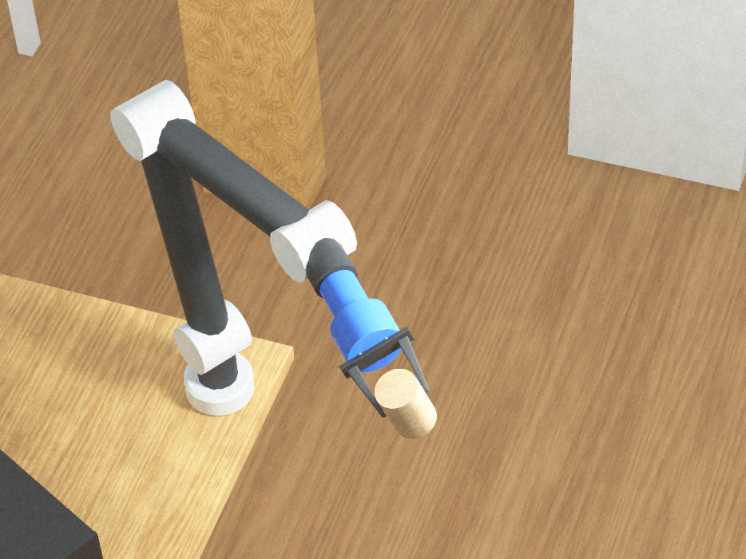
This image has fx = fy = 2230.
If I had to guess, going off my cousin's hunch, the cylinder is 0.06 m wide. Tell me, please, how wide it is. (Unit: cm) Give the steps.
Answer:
Distance from the camera ≈ 243.6 cm
Opposite edges: (386, 415), (424, 392)
Size in the image = √((424 - 386)² + (415 - 392)²) = 44 px
Real size = distance from the camera × size in the image / focal length = 243.6 × 44 / 2230 = 4.8 cm
